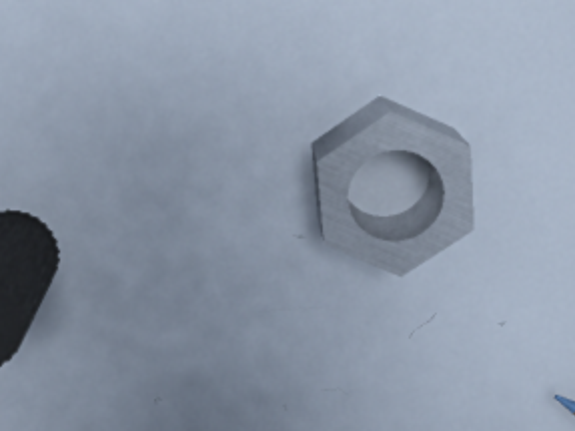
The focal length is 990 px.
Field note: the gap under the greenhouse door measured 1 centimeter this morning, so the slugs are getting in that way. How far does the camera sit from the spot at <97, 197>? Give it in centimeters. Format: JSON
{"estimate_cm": 18.2}
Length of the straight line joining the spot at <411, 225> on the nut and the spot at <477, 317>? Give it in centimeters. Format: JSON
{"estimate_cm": 2.7}
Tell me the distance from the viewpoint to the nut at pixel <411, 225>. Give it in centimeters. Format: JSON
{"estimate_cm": 17.8}
